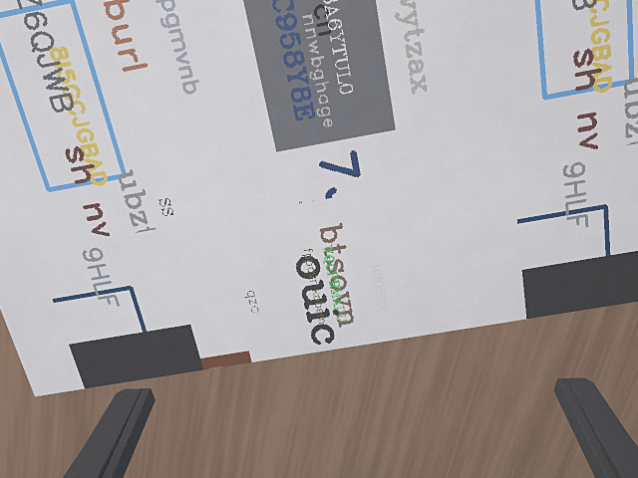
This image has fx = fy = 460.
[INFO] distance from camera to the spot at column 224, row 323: 19.4cm
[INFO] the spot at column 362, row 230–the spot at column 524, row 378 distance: 9.5cm
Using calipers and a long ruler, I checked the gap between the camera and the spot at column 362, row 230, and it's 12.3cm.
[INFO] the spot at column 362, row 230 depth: 12.3cm
